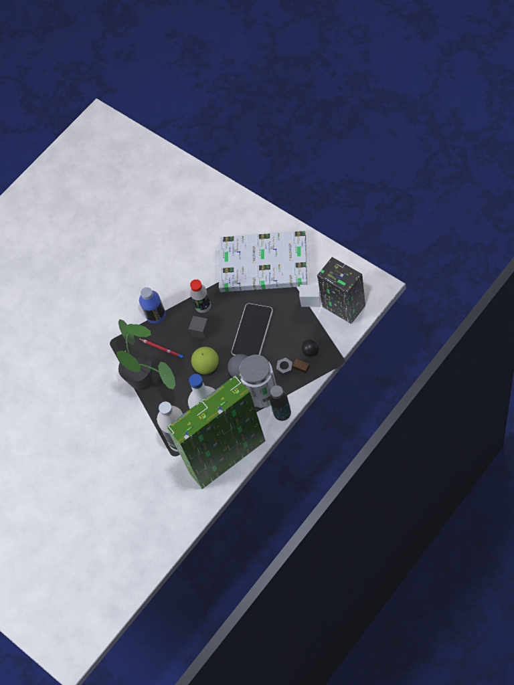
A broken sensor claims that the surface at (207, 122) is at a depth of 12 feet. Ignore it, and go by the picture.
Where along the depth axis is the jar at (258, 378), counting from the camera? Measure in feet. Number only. 9.5
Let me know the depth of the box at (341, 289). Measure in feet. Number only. 9.7
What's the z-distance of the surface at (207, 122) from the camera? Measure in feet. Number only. 14.1
